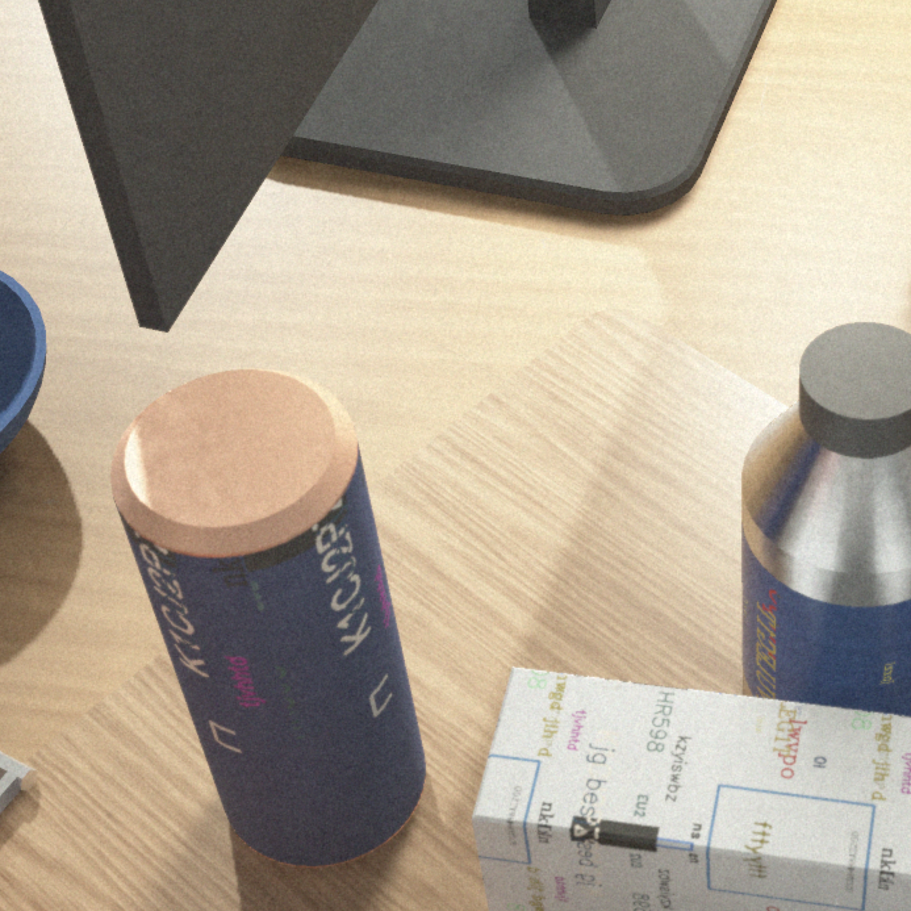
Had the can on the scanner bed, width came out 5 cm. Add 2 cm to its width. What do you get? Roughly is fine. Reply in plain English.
It works out to 7 cm.

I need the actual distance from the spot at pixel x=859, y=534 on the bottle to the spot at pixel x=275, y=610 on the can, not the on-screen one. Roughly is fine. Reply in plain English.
As the crow flies, the spot at pixel x=859, y=534 on the bottle to the spot at pixel x=275, y=610 on the can is 13 cm.

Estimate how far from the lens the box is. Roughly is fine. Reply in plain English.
The distance from the camera to the box is 42 cm.

